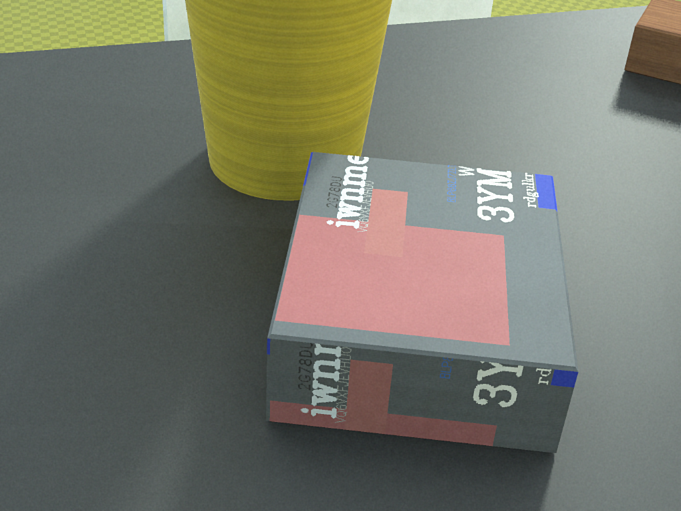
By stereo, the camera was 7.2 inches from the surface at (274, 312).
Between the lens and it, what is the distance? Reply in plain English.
7.2 inches, as you mentioned.
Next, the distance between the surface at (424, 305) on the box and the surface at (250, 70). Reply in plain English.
I get 2.9 inches.
